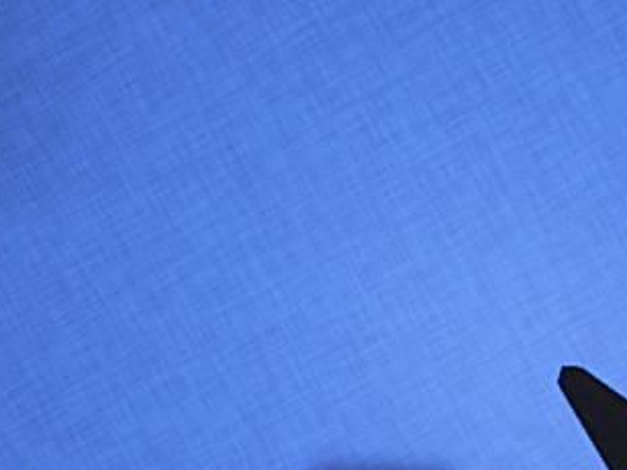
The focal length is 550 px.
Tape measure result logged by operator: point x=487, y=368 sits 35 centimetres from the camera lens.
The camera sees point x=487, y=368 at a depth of 35 centimetres.
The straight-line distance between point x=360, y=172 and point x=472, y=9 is 12 centimetres.
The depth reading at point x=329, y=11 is 34 centimetres.
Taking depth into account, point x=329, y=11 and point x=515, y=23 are 11 centimetres apart.
